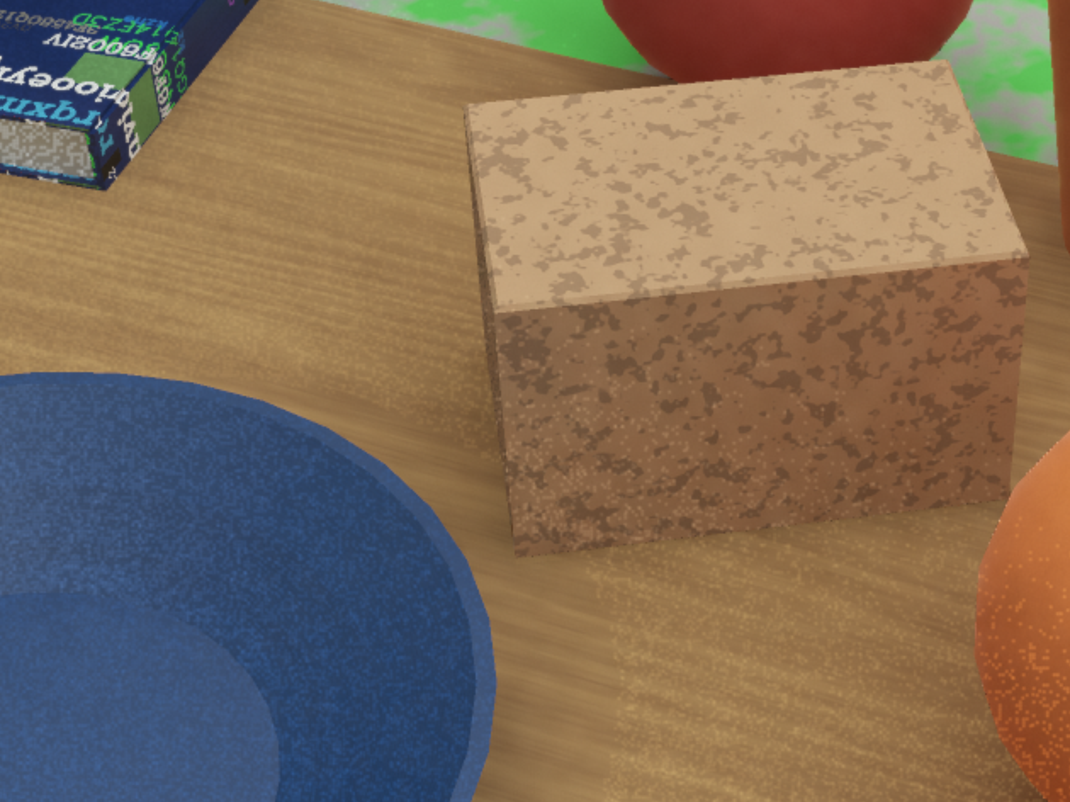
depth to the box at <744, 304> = 0.395 metres
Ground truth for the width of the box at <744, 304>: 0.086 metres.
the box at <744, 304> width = 0.086 metres
